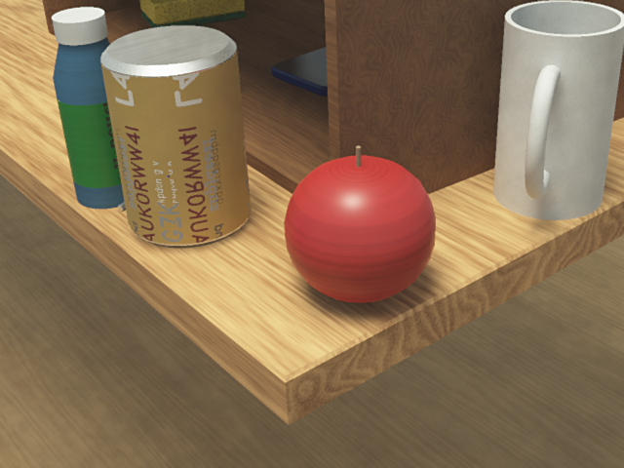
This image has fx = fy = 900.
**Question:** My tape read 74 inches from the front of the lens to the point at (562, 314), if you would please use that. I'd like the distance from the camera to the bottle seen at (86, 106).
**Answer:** 26.5 inches

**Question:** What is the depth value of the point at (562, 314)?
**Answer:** 74 inches

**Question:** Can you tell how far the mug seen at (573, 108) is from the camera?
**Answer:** 24.7 inches

